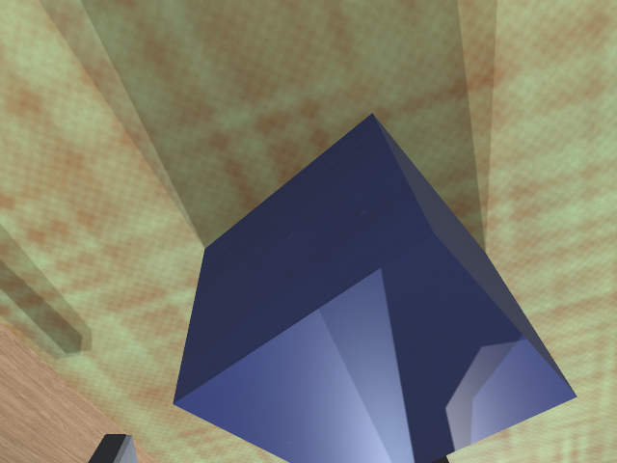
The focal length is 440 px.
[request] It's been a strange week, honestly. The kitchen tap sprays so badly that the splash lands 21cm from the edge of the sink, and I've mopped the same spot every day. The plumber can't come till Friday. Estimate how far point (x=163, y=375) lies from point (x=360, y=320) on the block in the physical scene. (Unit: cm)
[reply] 7.4 centimetres
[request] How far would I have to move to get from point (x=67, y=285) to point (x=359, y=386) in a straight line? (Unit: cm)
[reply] 6.4 centimetres
